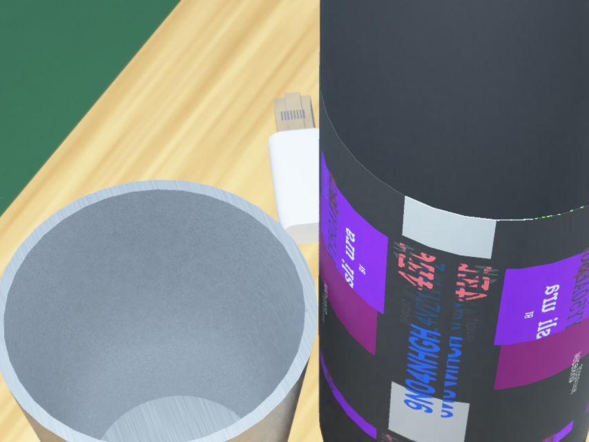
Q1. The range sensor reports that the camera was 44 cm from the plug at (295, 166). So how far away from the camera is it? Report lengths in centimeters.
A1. 44 cm

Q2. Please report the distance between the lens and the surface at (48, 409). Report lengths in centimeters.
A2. 36.9 cm

